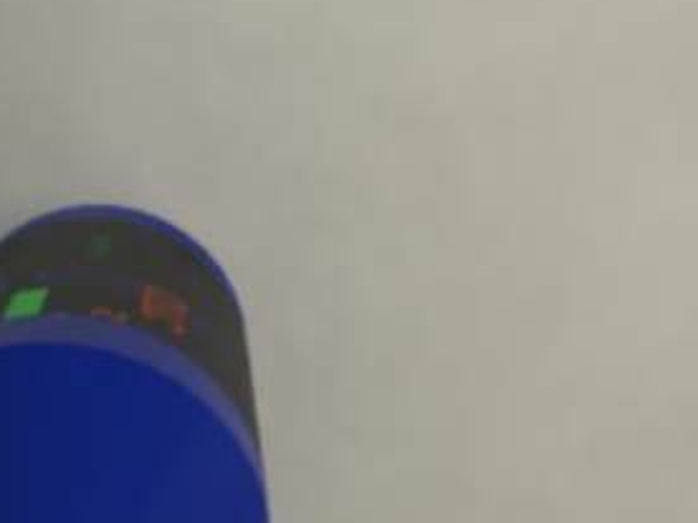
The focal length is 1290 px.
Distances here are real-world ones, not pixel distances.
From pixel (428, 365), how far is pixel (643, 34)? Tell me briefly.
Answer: The distance from pixel (428, 365) to pixel (643, 34) is 8.9 cm.
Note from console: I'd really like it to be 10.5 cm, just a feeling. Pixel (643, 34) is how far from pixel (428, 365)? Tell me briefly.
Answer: The straight-line distance between pixel (428, 365) and pixel (643, 34) is 8.9 cm.
